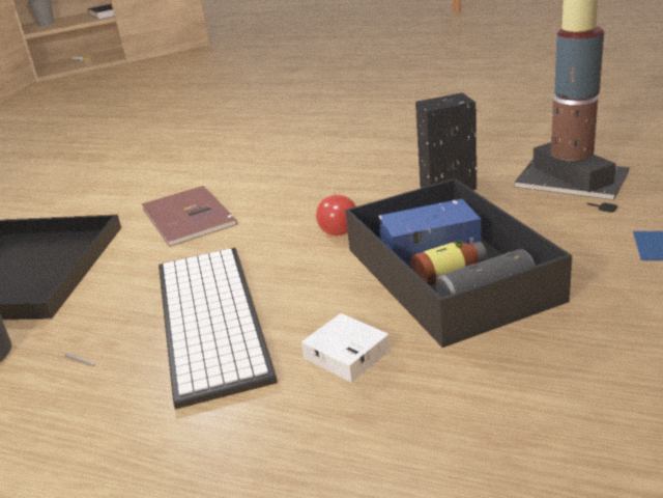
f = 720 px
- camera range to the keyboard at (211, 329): 1.008 m.
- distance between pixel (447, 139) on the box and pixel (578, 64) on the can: 0.244 m.
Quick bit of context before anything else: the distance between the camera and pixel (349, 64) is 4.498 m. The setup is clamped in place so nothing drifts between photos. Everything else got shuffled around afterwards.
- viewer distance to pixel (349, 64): 4.498 m.
